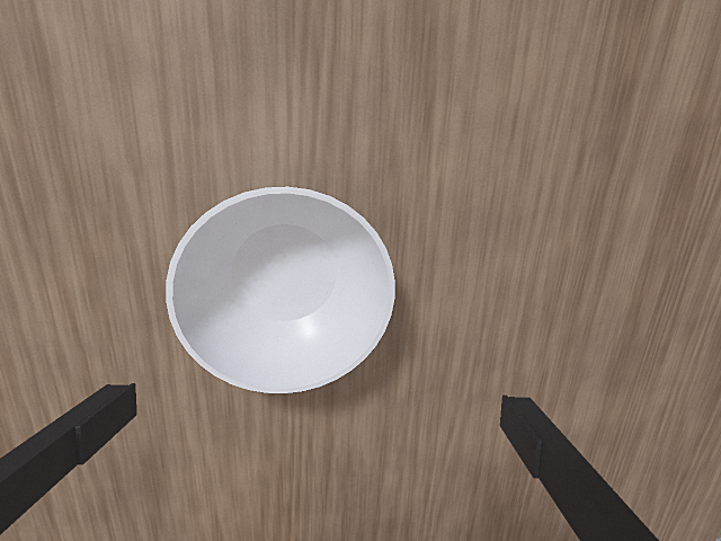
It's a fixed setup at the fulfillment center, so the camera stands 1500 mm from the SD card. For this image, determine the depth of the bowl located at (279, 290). roughly 247 mm
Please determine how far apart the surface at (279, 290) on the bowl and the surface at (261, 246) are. roughly 29 mm
